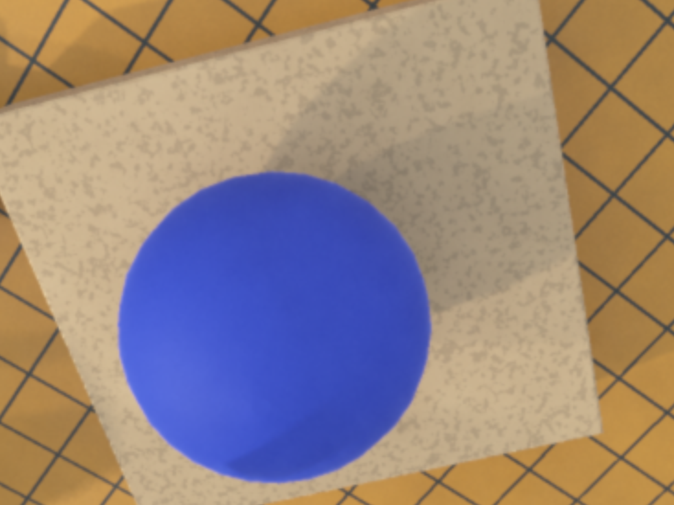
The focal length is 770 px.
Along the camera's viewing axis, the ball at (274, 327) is 13.5 cm out.
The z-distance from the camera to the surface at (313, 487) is 22.3 cm.
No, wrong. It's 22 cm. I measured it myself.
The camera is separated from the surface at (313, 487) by 22 cm.
